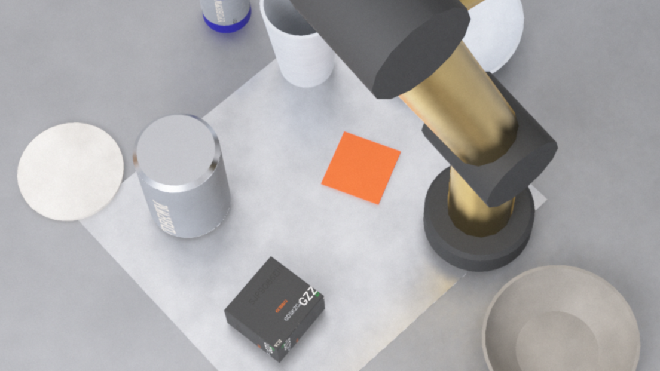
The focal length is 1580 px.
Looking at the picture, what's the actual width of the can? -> 0.07m.
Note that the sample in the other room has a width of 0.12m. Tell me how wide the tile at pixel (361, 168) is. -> 0.06m.
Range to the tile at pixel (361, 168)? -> 1.44m.
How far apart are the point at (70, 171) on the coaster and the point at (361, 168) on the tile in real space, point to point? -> 0.26m.
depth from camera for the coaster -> 1.44m.
